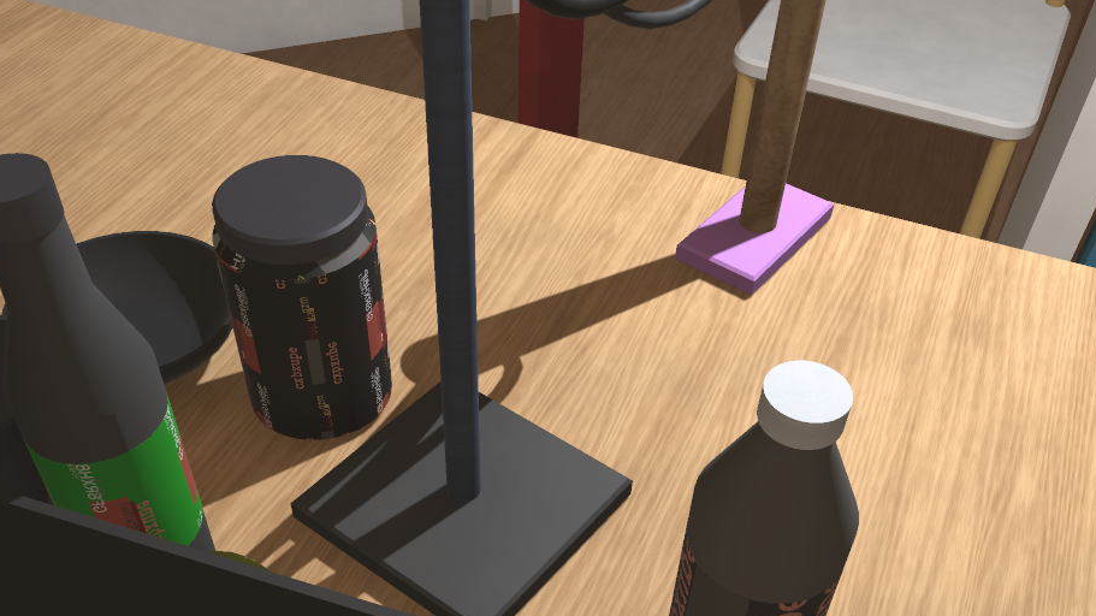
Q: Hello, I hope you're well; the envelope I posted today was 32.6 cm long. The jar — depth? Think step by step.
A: Real span ~ 7.7 cm
Edge pixels: (230, 314), (380, 279)
Span in the image = sqrt((380 - 230)**2 + (314 - 279)**2) = 154 px
Focal length ~ 1120 px
Distance = focal length * real span / span in the image = 1120 * 7.7 / 154 = 56.0 cm
